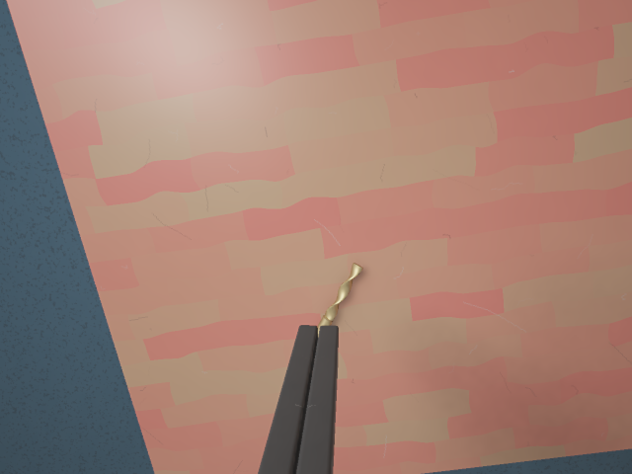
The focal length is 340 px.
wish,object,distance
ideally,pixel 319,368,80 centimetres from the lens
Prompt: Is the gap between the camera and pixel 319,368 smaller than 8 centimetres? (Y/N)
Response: N

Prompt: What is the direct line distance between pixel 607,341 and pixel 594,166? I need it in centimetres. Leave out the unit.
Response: 13

